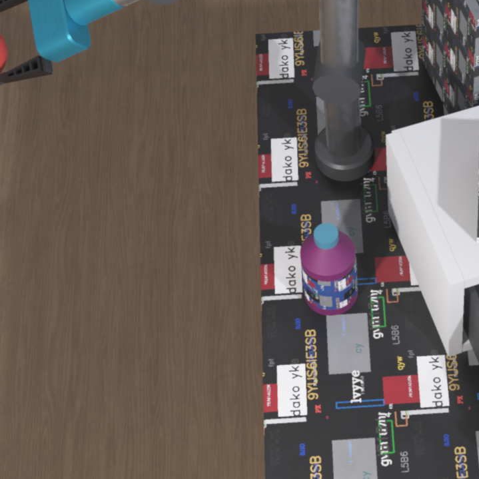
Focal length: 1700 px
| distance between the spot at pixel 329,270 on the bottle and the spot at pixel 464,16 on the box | 0.36 m. |
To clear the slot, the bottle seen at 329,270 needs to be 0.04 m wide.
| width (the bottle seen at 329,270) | 0.07 m. |
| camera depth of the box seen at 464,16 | 2.11 m. |
